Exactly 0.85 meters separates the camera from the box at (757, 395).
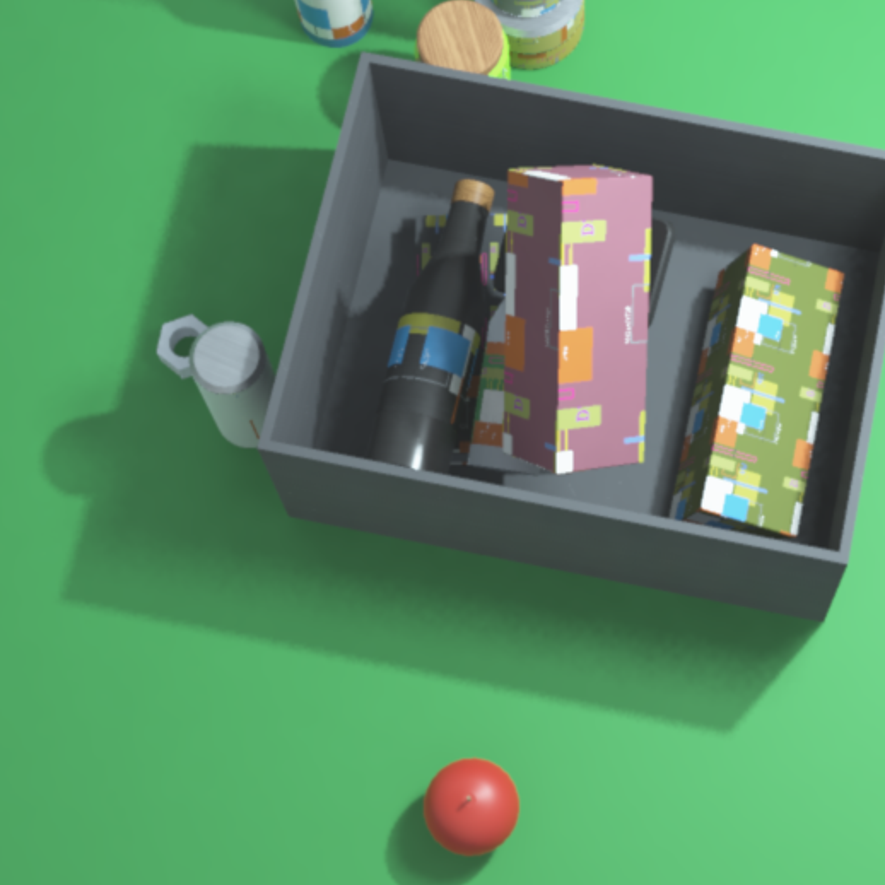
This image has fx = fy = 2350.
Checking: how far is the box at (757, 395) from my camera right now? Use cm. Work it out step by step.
Distance ≈ 85.0 cm (given)
There's nothing to calculate: the depth is 85.0 cm.
